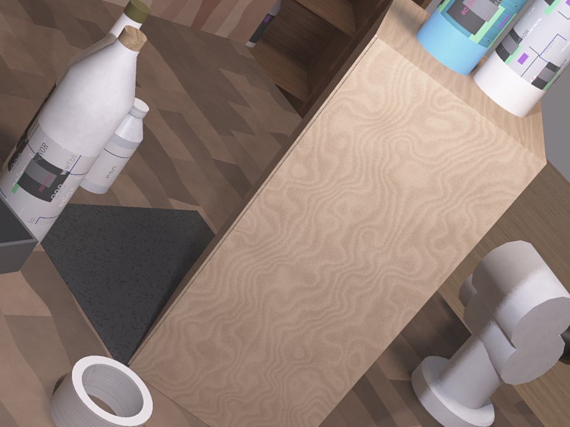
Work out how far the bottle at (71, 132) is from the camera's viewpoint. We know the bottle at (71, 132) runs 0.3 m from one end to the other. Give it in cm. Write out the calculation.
Actual size ≈ 30.0 cm (from the question)
Edge pixels: (16, 212), (138, 29)
Size in pixels = √((138 - 16)² + (212 - 29)²) = 220 px
Focal length ≈ 1110 px
Depth = focal length · actual size / size in pixels = 1110 · 30.0 / 220 = 151.4 cm
